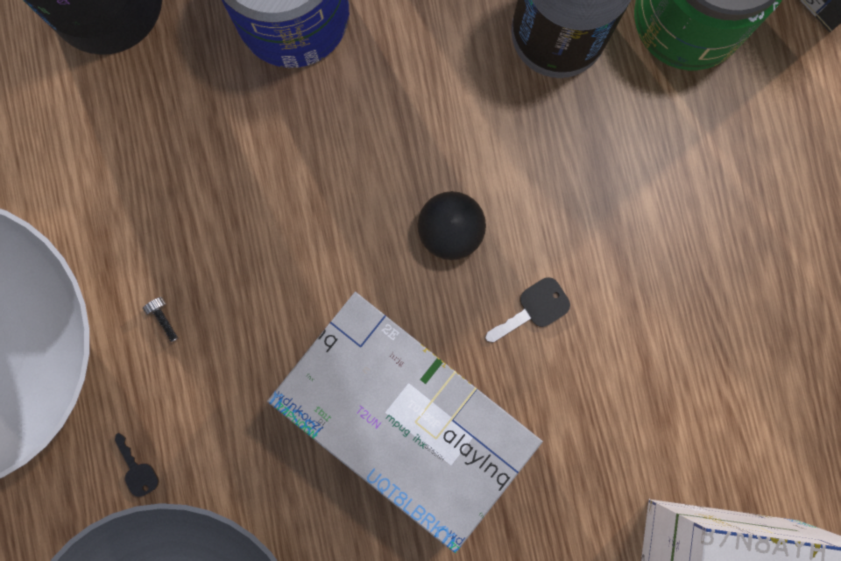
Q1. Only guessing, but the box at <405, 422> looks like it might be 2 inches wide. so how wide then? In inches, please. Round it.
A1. The box at <405, 422>: about 3 inches.

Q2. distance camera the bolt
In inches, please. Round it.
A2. It's 31 inches away.

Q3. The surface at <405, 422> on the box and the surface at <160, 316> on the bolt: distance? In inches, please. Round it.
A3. Straight line: 7 inches.

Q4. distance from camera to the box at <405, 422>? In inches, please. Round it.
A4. Around 28 inches.

